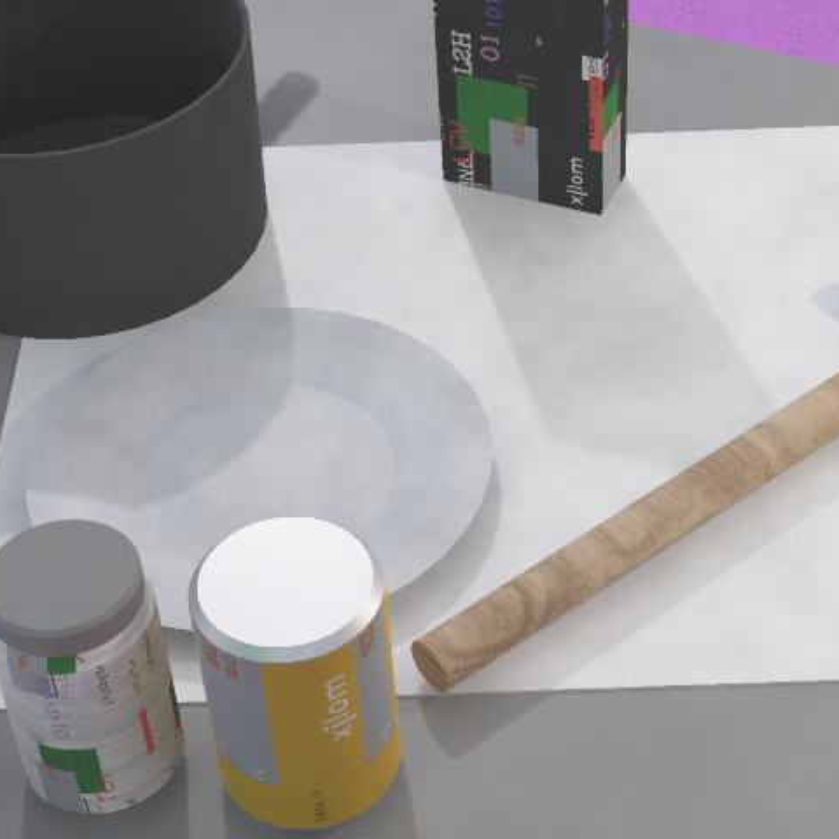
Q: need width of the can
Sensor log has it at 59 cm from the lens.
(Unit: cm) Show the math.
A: Distance from the camera: about 59.0 cm (your figure)
Opposite edges: (205, 686), (392, 659)
Size in the image = sqrt((392 - 205)^2 + (686 - 659)^2) = 189 px
Focal length: about 2080 px
Physical size = distance from the camera * size in the image / focal length = 59.0 * 189 / 2080 = 5.4 cm
